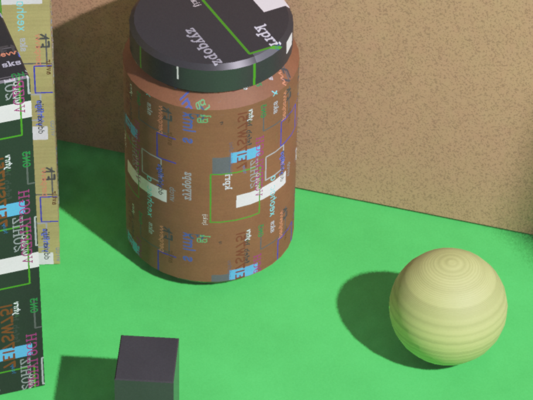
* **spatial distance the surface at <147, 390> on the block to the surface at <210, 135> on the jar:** 11.2 centimetres
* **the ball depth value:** 109.2 centimetres
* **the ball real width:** 4.8 centimetres
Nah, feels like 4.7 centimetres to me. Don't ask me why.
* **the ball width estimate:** 4.8 centimetres
